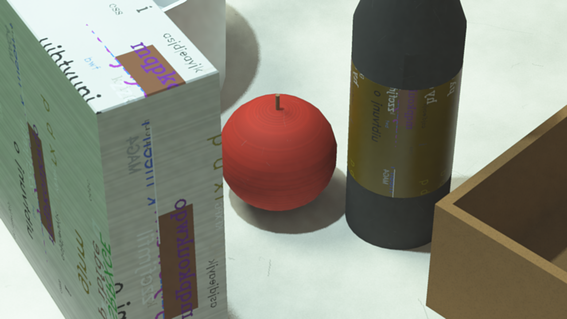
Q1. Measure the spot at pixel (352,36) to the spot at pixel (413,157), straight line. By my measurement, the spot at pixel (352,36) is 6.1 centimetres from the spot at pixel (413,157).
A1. 6.1 centimetres

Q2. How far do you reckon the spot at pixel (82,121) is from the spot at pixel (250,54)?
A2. About 28.7 centimetres

